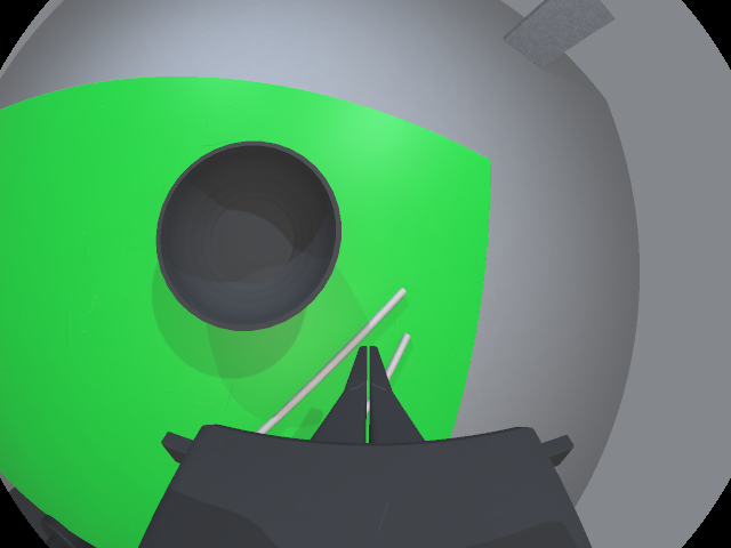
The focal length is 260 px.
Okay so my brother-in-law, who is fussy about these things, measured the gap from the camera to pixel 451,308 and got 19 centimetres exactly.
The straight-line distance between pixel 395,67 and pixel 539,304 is 172 centimetres.
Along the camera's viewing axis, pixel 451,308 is 19 centimetres out.
